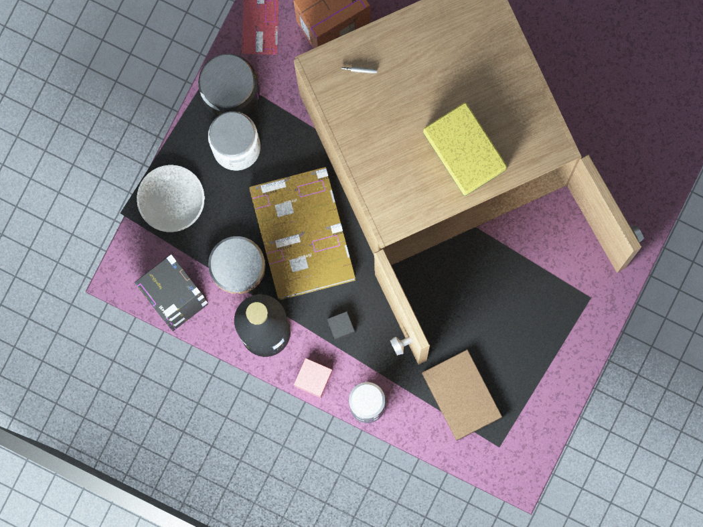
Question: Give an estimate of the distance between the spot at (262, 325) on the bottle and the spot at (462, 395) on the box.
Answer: Straight line: 0.38 m.

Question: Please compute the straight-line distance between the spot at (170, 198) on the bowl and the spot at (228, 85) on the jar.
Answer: It comes to 0.21 m.

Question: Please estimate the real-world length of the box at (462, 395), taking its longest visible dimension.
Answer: 0.11 m, roughly.

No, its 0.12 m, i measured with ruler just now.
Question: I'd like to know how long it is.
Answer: 0.12 m end to end.

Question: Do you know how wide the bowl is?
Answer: 0.11 m

